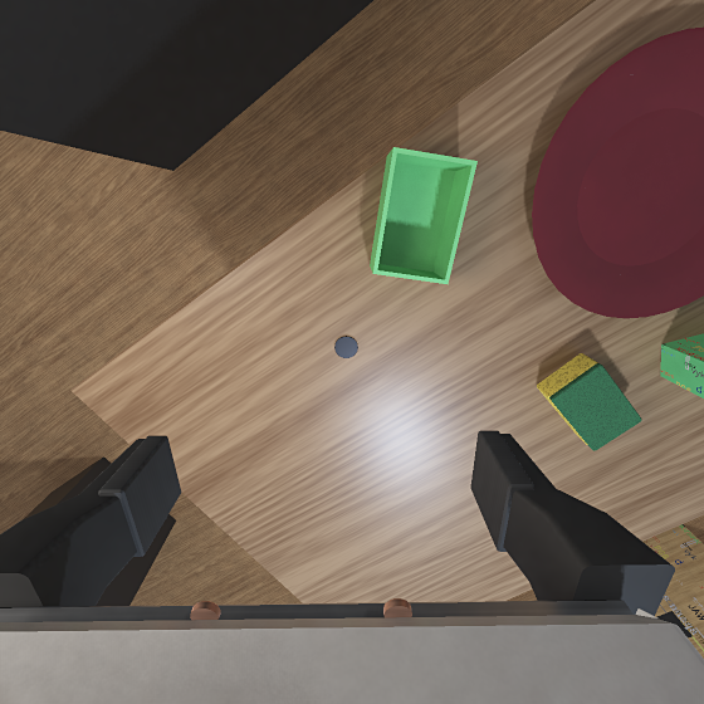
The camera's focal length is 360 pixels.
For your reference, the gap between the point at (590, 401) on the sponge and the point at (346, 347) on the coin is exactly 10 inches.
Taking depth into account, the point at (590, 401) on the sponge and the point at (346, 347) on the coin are 10 inches apart.
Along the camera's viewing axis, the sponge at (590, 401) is 14 inches out.
